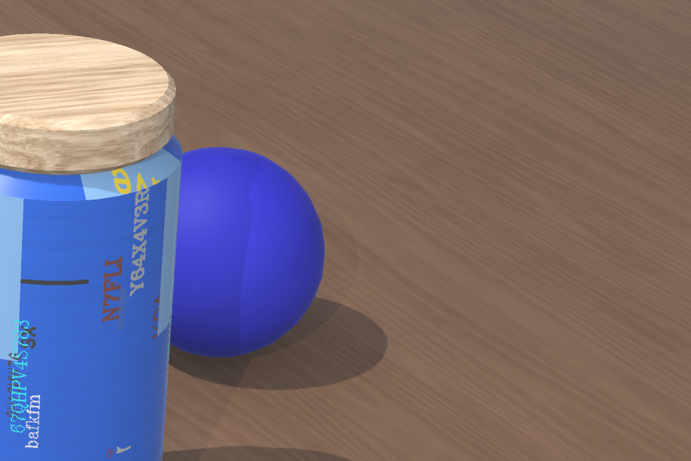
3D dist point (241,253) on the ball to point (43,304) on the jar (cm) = 13.9
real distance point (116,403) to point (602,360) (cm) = 22.3
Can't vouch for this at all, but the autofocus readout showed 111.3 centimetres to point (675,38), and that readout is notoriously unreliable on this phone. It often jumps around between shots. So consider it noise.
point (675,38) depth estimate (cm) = 113.5
